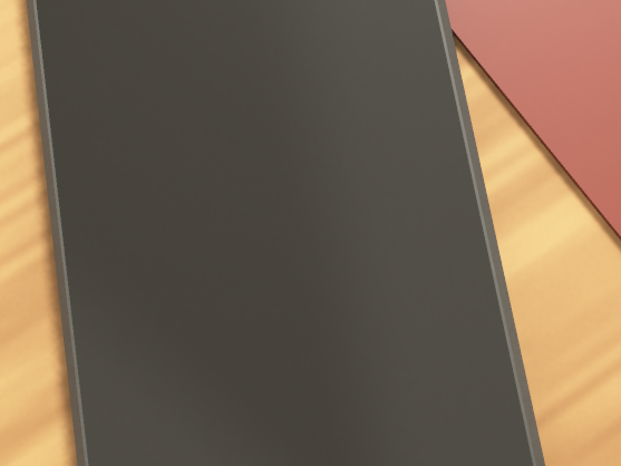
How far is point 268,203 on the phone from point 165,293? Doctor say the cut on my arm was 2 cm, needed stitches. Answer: 2.1 cm
